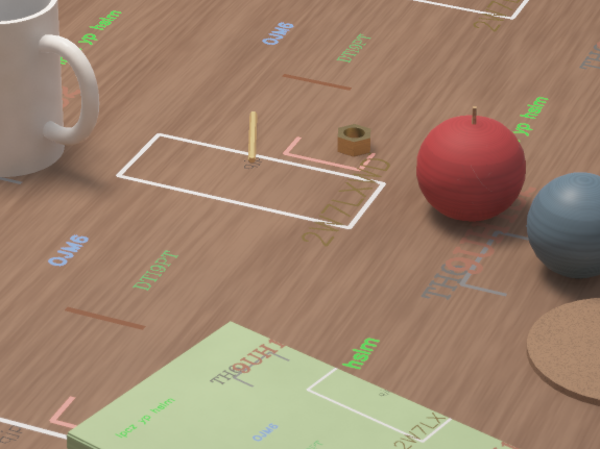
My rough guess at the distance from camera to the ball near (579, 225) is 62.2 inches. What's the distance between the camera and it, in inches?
47.4
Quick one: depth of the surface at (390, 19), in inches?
59.4
